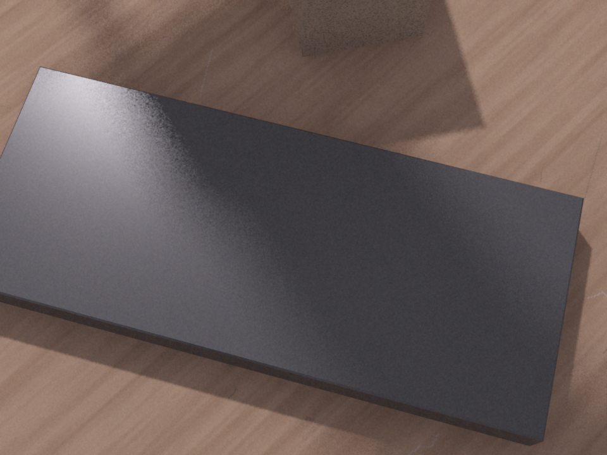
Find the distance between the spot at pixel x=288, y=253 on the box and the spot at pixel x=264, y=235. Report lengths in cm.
1.3 centimetres

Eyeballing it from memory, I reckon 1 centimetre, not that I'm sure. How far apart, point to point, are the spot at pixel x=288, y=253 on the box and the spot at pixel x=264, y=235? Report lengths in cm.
1.3 centimetres

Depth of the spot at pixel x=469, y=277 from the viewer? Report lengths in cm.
34.2 centimetres

